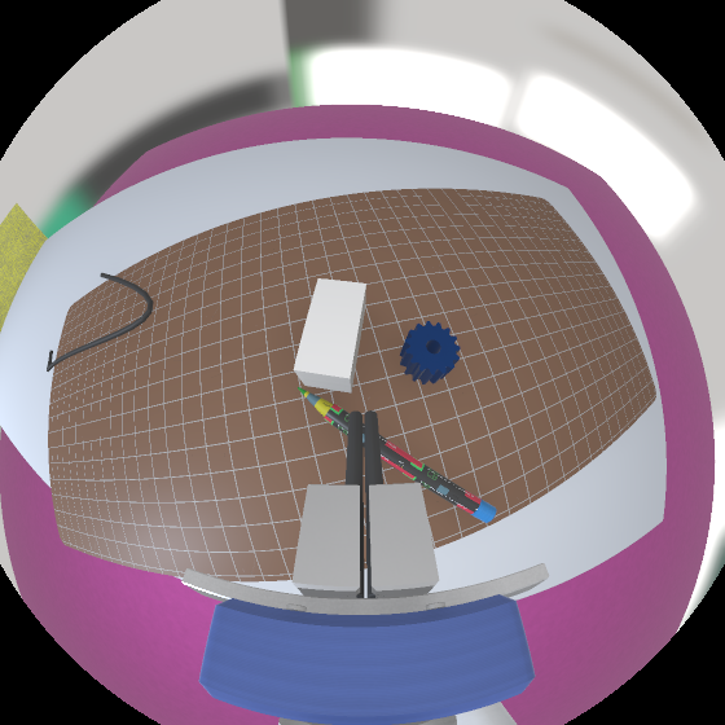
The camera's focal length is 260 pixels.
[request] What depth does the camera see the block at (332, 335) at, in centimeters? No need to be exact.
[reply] 13 cm
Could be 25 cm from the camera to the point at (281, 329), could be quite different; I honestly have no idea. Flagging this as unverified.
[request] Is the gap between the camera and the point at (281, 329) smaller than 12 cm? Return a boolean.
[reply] false
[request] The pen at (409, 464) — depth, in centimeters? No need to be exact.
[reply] 13 cm
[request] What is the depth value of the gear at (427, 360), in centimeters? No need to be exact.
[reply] 14 cm
